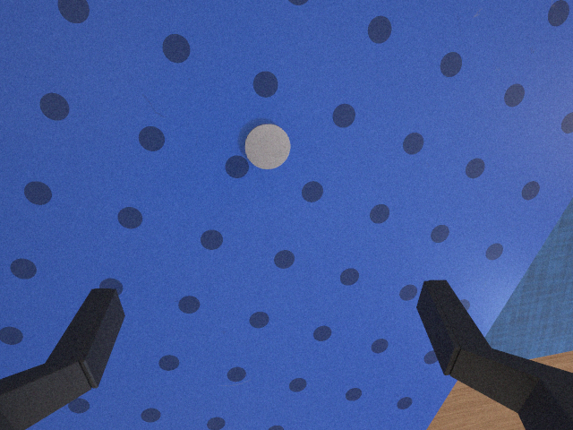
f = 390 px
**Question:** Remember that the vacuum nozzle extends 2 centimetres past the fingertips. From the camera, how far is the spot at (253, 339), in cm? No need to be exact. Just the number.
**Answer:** 21

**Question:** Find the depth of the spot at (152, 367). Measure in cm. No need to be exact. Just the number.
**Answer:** 21

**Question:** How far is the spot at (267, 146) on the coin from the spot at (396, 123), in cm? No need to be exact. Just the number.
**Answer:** 6

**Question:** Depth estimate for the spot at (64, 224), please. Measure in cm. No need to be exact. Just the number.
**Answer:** 17

